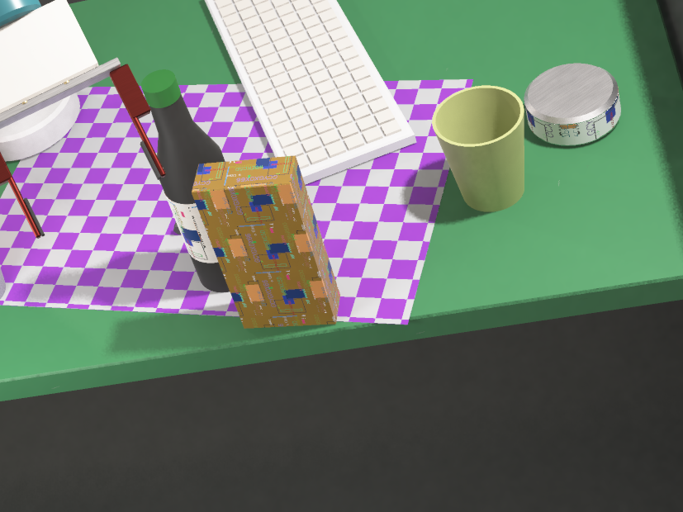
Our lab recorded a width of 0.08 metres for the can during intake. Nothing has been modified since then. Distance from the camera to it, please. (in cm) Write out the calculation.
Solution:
True size: about 8.0 cm (given)
Opposite edges: (526, 112), (618, 97)
Size in pixels = sqrt((618 - 526)^2 + (112 - 97)^2) = 93 px
Focal length: about 1540 px
Depth = focal length * true size / size in pixels = 1540 * 8.0 / 93 = 132.5 cm
